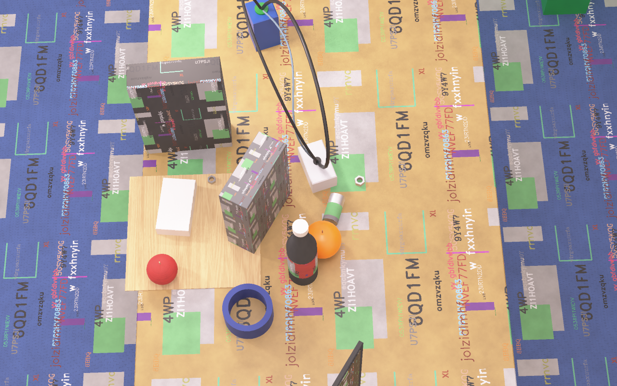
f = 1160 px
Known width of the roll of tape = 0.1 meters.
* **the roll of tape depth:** 2.39 meters.
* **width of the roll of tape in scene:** 0.1 meters.
